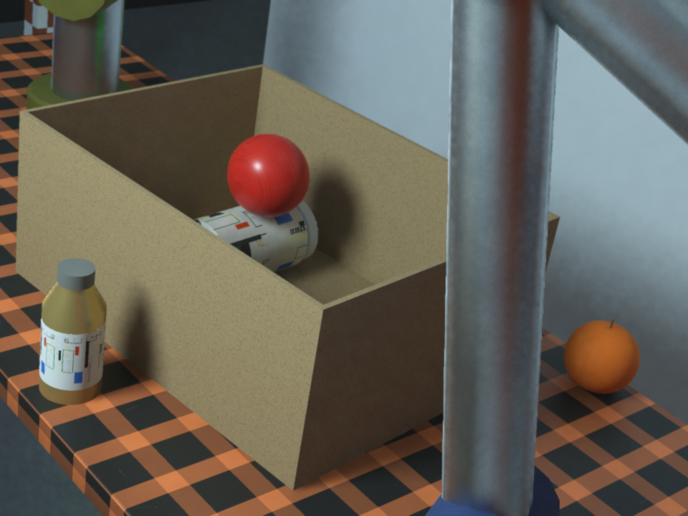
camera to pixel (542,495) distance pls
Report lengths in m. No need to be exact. 0.8 metres from the camera.
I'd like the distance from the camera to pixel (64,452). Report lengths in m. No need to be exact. Its depth is about 0.99 metres.
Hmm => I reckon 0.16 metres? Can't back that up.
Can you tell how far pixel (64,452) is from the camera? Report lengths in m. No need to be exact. Maybe 0.99 metres.
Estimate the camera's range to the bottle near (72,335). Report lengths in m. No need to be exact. Approximately 1 metre.
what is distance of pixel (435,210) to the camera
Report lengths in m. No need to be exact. I'd estimate 1.2 metres.
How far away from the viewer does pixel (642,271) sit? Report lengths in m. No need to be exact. I'd say 1.57 metres.
